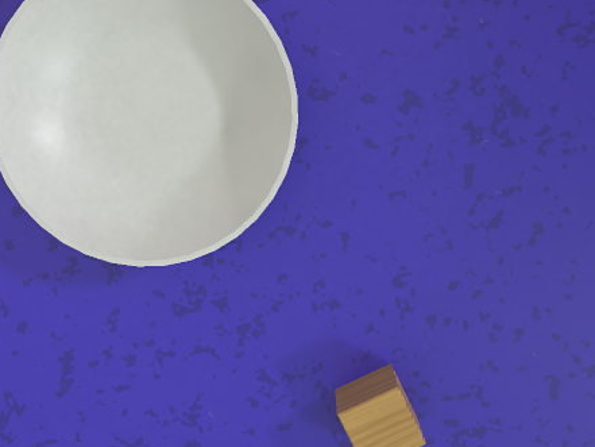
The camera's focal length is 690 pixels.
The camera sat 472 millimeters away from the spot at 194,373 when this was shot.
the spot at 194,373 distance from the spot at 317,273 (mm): 108
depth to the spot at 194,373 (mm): 472
